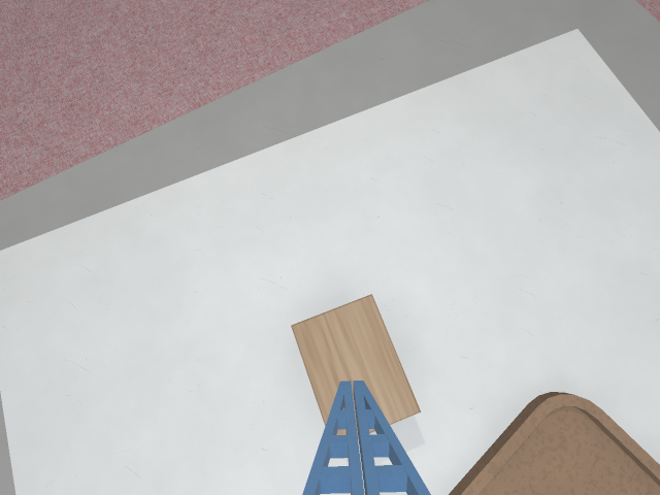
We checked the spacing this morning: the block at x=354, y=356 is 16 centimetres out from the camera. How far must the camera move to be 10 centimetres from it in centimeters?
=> 6 centimetres
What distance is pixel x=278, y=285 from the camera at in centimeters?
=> about 22 centimetres
